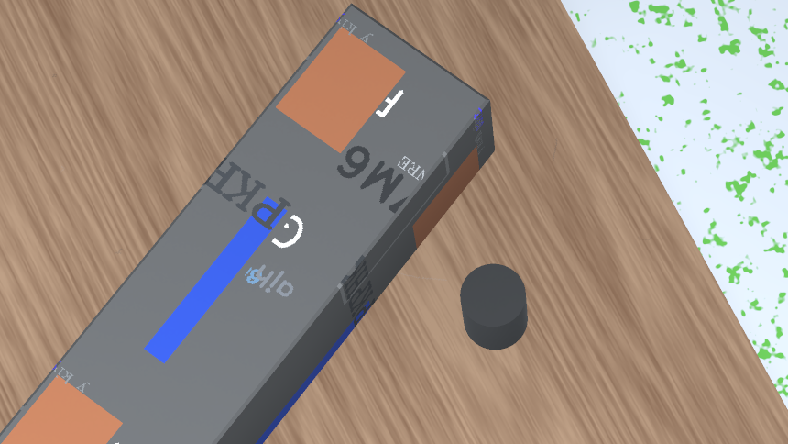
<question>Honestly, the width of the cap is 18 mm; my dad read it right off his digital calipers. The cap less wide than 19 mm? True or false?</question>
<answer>True.</answer>
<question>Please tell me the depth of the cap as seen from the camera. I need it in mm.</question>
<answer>870</answer>
